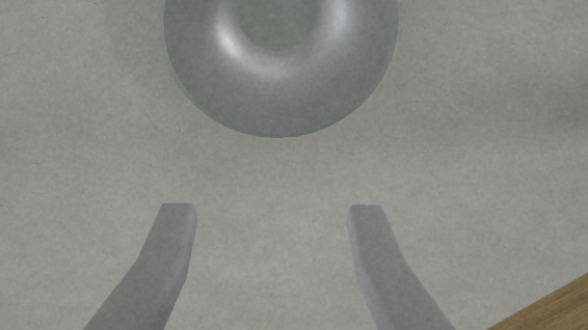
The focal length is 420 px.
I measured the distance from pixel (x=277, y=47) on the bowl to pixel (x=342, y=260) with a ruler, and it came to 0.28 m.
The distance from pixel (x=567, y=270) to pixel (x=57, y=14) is 0.615 m.
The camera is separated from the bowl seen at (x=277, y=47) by 0.328 m.
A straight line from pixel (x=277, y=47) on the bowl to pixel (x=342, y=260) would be 0.28 m long.
